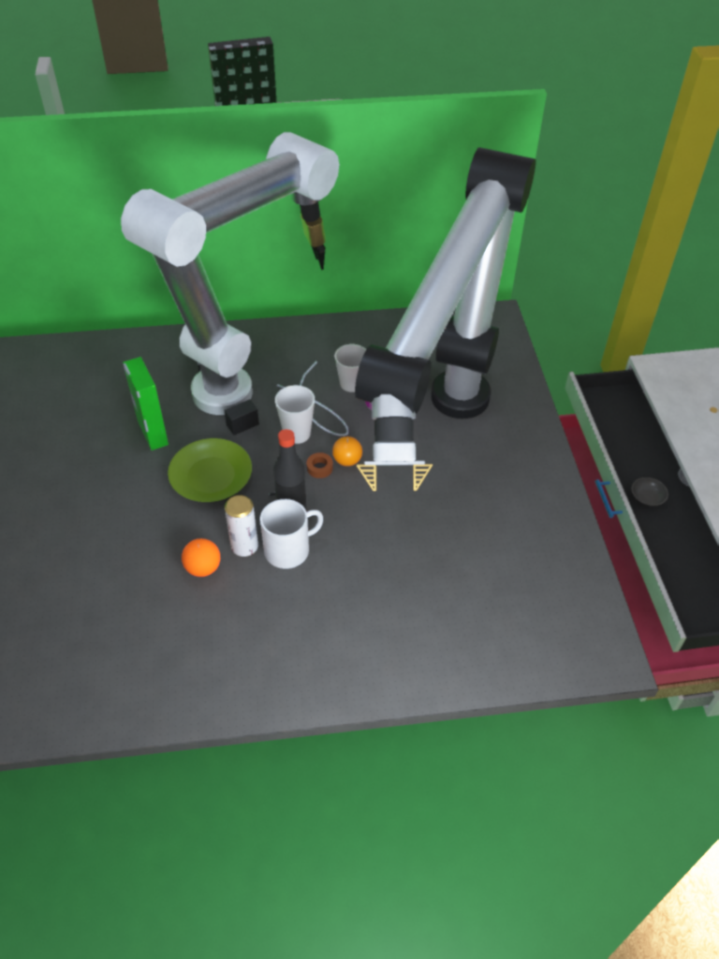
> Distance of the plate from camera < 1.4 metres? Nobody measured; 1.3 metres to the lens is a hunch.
Nope.
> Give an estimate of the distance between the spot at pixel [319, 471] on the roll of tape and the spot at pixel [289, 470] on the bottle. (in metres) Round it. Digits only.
0.2
